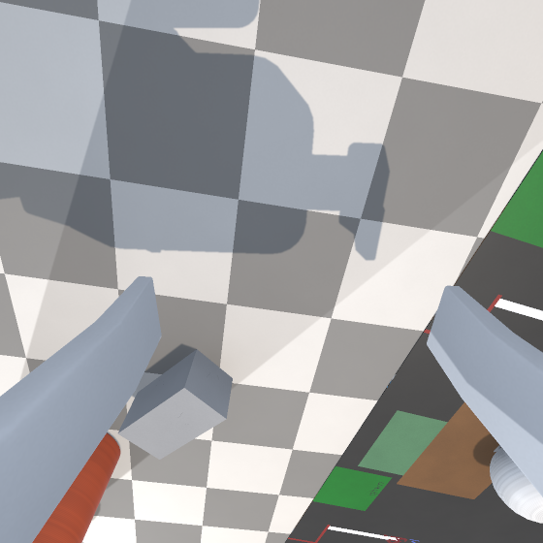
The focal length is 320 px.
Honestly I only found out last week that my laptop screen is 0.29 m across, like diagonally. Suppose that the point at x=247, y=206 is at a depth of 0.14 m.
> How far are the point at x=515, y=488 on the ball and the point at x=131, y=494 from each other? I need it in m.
0.256
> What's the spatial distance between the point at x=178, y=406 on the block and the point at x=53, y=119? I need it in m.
0.136
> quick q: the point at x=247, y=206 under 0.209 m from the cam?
Yes
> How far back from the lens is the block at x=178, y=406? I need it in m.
0.159
